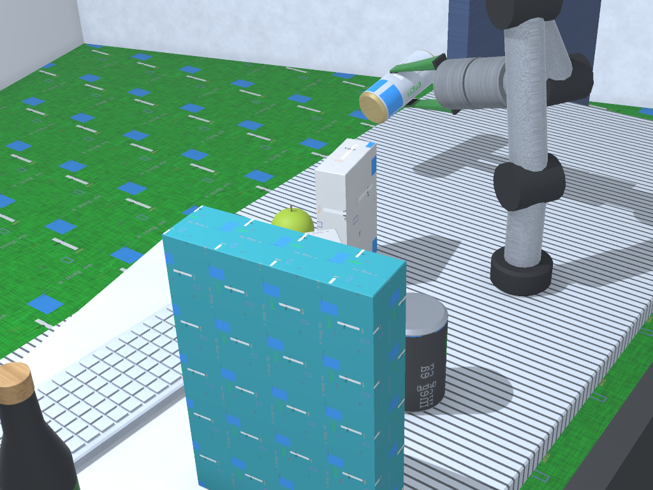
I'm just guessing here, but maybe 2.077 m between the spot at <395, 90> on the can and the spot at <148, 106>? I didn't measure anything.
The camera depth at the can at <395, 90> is 1.355 m.
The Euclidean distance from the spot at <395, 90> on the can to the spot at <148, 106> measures 2.684 m.
